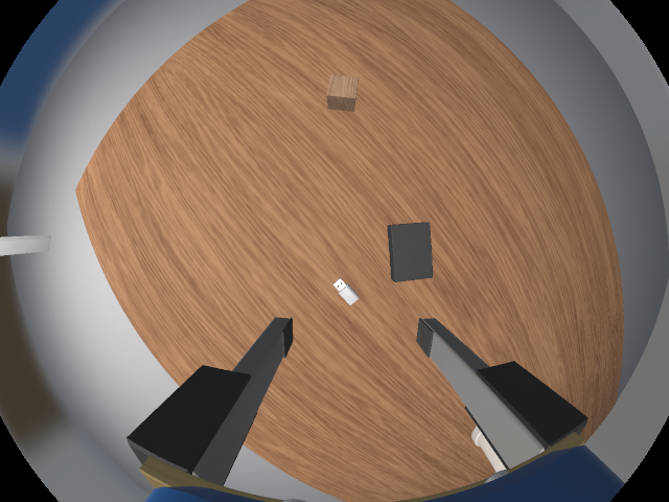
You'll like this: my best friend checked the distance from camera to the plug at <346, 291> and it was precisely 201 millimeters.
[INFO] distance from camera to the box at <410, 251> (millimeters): 189
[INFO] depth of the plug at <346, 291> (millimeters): 201
